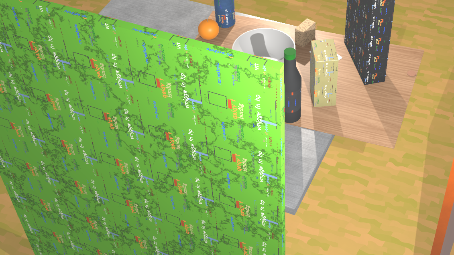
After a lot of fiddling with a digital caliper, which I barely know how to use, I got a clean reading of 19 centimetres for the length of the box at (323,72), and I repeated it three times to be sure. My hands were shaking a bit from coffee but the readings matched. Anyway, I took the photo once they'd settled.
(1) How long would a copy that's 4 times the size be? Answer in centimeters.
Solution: 76 centimetres
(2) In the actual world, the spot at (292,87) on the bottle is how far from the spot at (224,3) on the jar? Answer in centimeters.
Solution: around 46 centimetres
